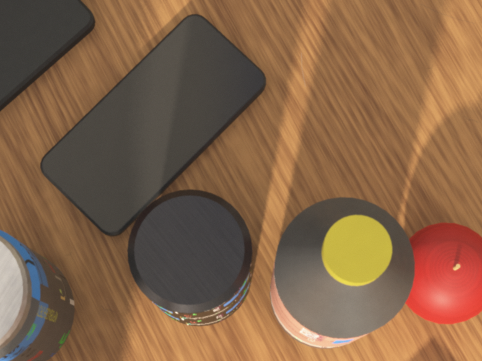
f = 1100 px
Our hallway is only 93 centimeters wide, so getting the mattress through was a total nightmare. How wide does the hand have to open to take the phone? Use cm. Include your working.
Distance from the camera ≈ 70.7 cm
Endpoints: (115, 85), (192, 162)
Apparent size = √((192 - 115)² + (162 - 85)²) = 109 px
Actual size = distance from the camera × apparent size / focal length = 70.7 × 109 / 1100 = 7.0 cm
